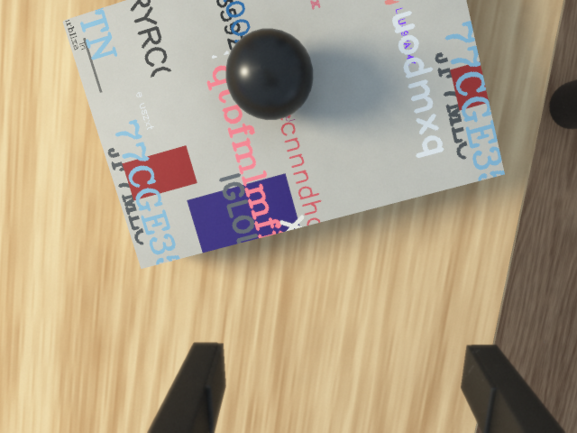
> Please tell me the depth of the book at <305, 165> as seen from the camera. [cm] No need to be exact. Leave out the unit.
25
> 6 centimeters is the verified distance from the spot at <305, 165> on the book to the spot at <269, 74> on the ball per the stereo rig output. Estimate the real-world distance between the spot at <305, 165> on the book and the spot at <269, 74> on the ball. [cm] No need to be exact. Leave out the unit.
6
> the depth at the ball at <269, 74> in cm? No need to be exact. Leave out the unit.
20
